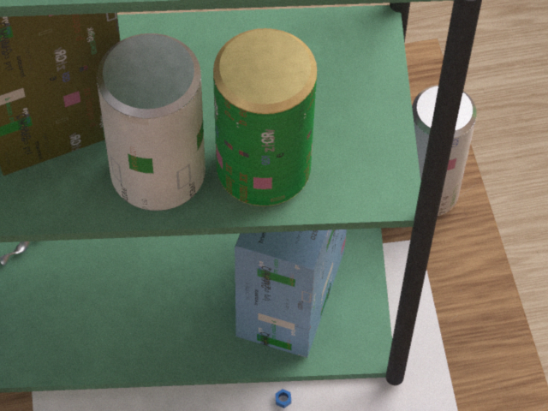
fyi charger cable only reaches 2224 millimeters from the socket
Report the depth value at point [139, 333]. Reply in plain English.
In camera coordinates, point [139, 333] has a depth of 1297 millimeters.

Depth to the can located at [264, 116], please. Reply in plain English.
The camera sees the can located at [264, 116] at a depth of 971 millimeters.

